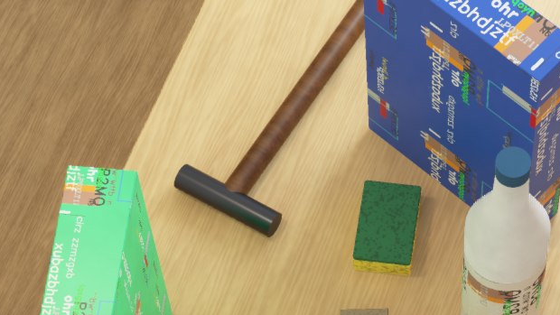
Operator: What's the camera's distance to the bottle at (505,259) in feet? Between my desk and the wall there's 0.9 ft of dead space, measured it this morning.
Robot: Depth: 5.9 ft.
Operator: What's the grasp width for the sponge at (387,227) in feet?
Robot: 0.2 ft, roughly.
